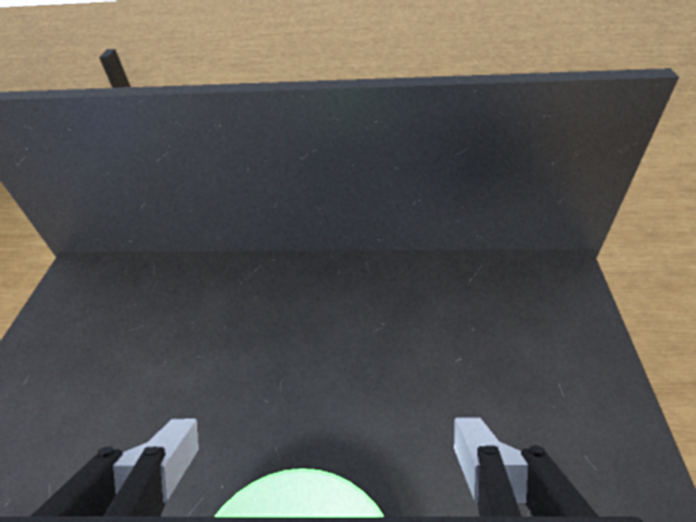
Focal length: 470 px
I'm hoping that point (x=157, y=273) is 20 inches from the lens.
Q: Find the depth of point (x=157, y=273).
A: 25.9 inches.
